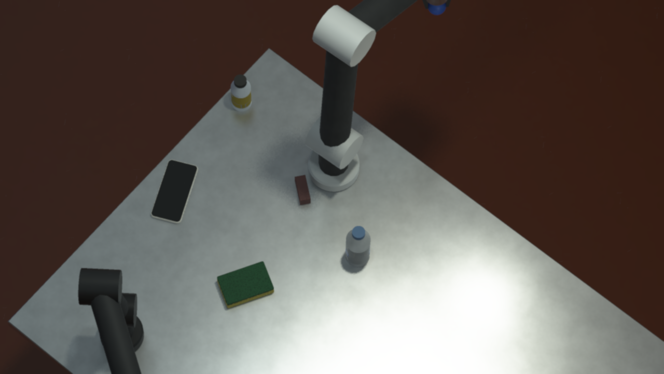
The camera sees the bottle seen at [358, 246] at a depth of 5.31 m.
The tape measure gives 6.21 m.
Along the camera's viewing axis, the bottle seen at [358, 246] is 6.21 m out.
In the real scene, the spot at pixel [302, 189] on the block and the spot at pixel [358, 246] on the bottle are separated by 0.27 m, point to point.
